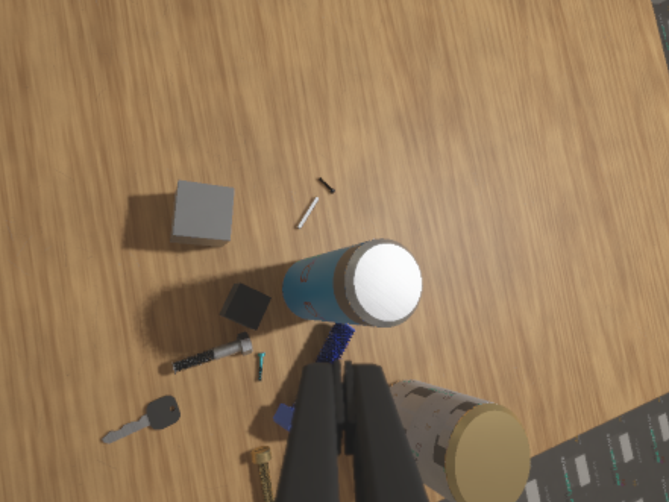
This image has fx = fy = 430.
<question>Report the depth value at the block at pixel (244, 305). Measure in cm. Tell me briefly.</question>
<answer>Measured from the camera, the block at pixel (244, 305) is 32.5 cm away.</answer>
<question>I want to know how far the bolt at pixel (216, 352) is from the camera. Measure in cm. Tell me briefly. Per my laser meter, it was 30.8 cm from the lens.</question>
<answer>In camera coordinates, the bolt at pixel (216, 352) has a depth of 30.8 cm.</answer>
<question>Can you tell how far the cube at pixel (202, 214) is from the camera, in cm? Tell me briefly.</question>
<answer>The cube at pixel (202, 214) sits 28.9 cm from the camera.</answer>
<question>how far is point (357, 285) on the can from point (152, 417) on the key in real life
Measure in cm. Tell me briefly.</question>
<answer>Straight-line distance, point (152, 417) on the key to point (357, 285) on the can: 17.9 cm.</answer>
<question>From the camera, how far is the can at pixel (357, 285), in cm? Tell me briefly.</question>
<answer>The z-distance from the camera to the can at pixel (357, 285) is 23.1 cm.</answer>
